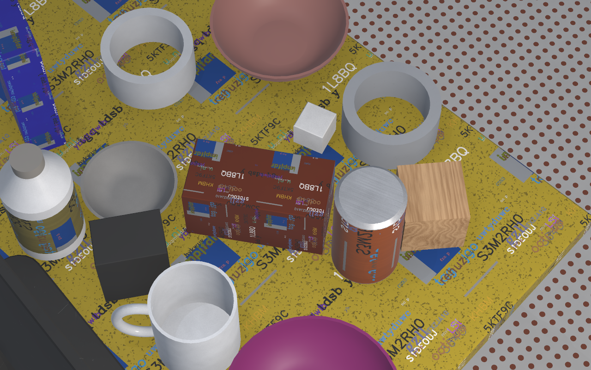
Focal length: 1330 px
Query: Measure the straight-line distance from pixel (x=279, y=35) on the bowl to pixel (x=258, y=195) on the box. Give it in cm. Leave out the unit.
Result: 24
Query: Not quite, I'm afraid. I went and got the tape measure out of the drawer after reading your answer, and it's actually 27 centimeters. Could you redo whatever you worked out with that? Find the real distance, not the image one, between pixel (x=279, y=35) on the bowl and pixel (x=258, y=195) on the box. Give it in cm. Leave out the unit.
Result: 27
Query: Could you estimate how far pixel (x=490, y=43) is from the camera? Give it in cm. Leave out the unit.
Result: 283
